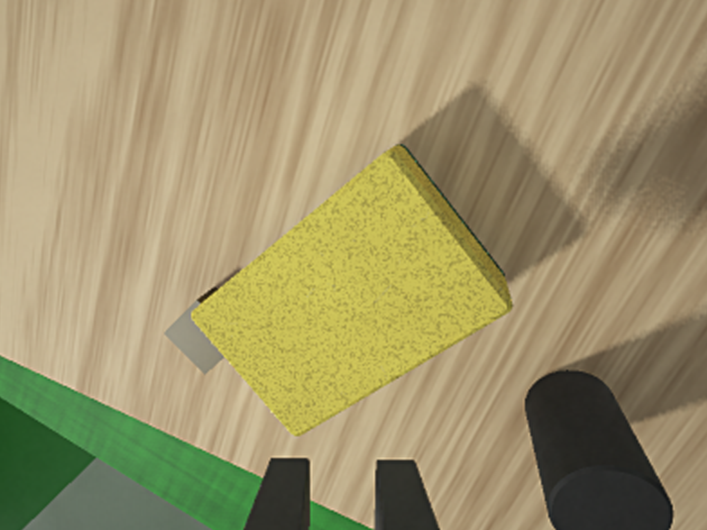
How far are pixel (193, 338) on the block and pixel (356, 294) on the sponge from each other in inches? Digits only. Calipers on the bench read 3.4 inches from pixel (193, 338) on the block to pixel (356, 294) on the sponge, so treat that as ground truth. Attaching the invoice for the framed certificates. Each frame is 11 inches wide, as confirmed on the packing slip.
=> 3.4
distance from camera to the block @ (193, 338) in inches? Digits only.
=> 8.3
